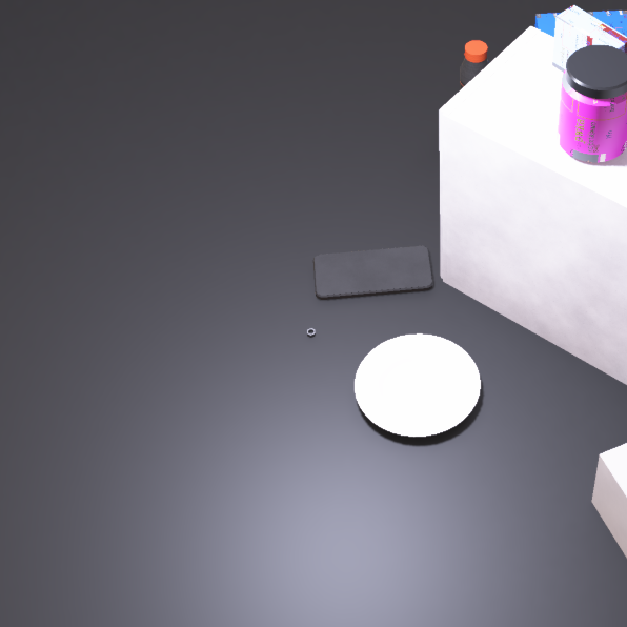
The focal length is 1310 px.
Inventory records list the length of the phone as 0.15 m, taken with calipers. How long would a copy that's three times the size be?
0.45 m
